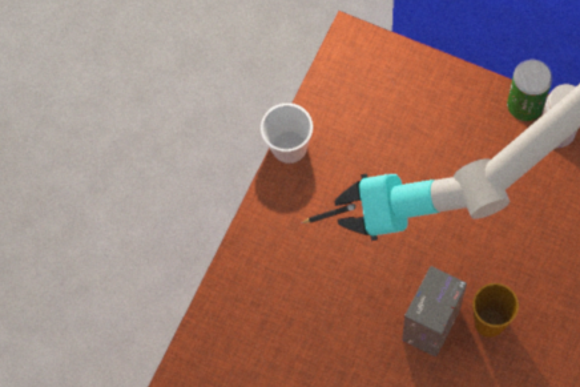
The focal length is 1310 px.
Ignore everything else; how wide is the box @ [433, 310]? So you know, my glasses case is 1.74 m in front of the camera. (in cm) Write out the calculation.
Depth ≈ 205.3 cm
Edges: (412, 300), (454, 321)
Apparent span = √((454 - 412)² + (321 - 300)²) = 47 px
Actual span = depth · apparent span / focal length = 205.3 · 47 / 1310 = 7.4 cm
